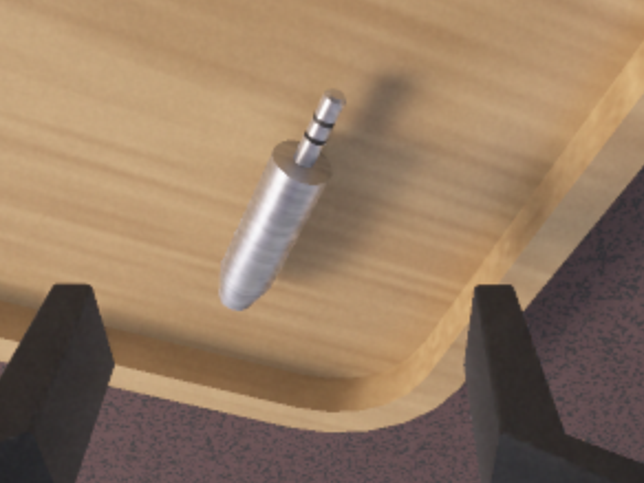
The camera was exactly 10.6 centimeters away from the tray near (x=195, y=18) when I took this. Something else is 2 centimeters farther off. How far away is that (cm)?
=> 12.6
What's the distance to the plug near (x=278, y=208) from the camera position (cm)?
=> 11.8
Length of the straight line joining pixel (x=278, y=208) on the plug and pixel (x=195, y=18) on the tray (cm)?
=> 3.1
